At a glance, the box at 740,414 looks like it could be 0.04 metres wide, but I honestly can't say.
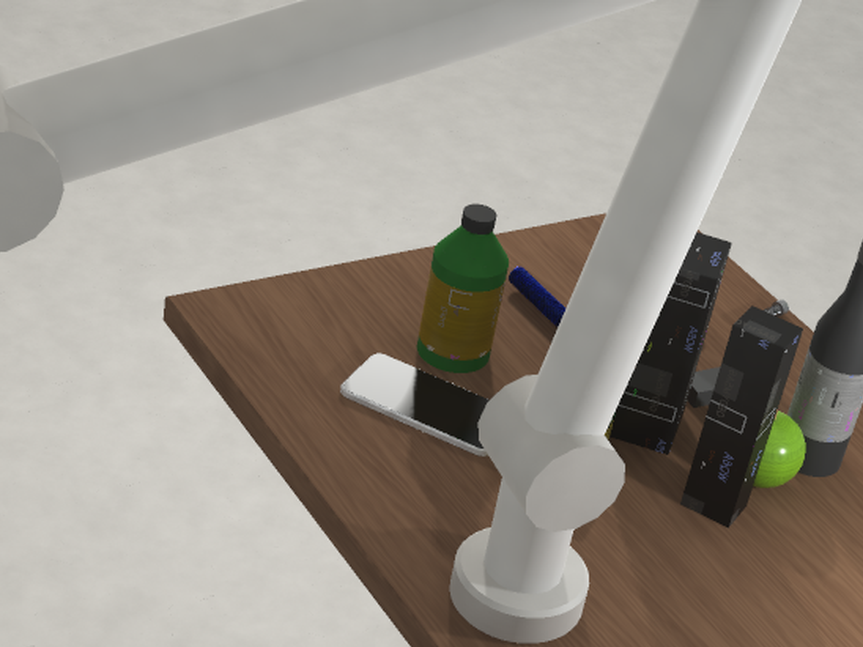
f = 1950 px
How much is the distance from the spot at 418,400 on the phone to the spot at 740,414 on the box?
0.3 metres
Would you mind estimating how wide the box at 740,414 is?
0.05 metres
